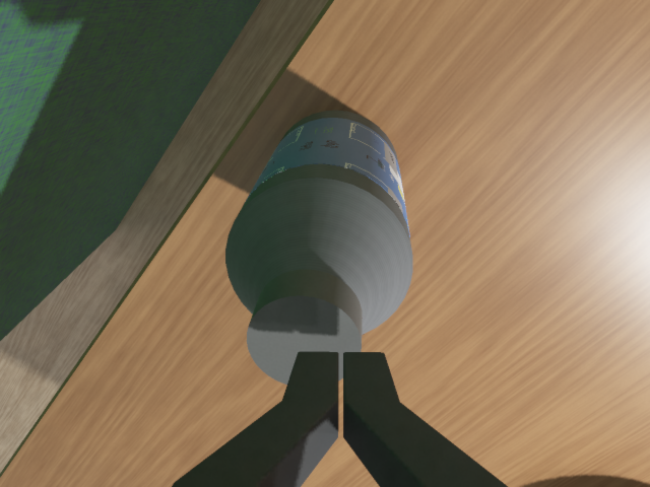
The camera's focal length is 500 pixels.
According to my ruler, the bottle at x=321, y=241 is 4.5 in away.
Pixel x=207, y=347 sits 9.7 in from the camera.
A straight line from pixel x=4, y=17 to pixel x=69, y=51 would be 3 in long.
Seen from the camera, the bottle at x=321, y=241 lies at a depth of 4.5 in.
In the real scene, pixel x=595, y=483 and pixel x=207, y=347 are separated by 8.5 in, point to point.
